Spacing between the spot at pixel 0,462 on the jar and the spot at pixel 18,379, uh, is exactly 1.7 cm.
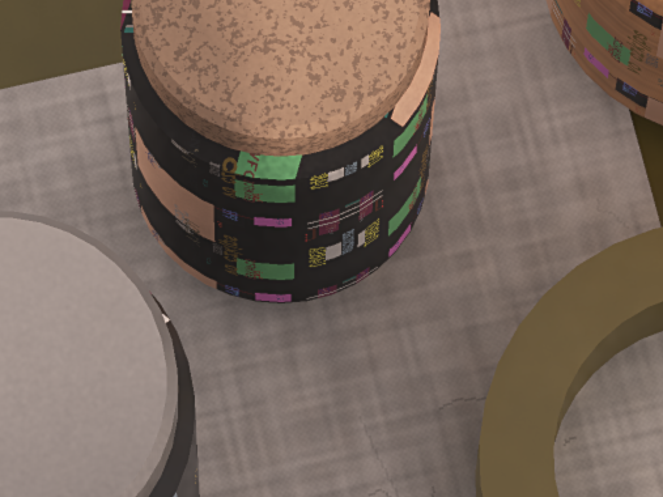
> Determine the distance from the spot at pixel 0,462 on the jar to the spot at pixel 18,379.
1.7 cm.
